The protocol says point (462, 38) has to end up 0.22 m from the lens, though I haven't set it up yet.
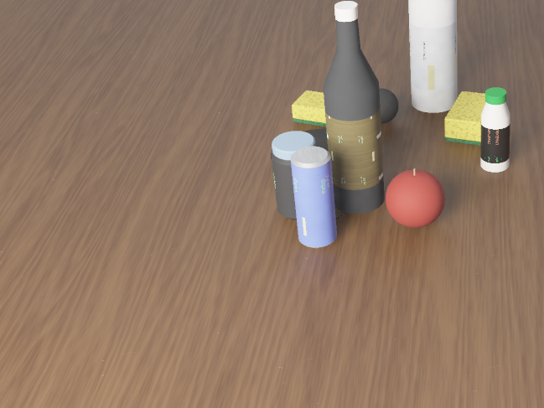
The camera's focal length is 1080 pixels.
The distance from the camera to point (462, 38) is 1.98 m.
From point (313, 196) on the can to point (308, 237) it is 0.07 m.
